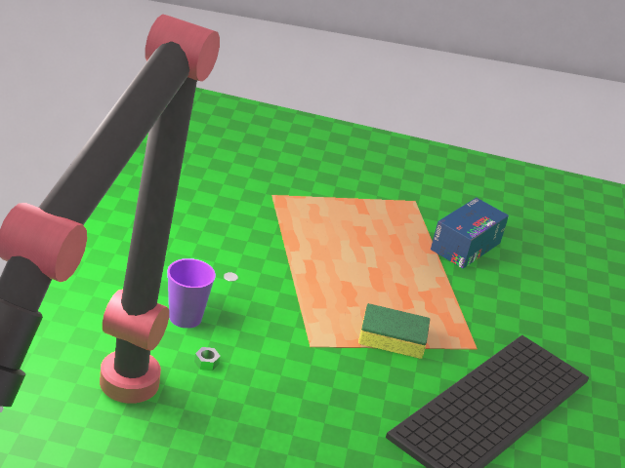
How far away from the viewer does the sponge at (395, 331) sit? 1.9 m
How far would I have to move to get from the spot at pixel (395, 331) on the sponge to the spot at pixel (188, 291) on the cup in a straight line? 0.33 m
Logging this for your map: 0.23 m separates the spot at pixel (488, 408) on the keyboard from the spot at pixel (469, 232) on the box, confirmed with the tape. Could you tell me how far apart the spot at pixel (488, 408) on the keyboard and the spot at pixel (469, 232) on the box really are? 0.23 m
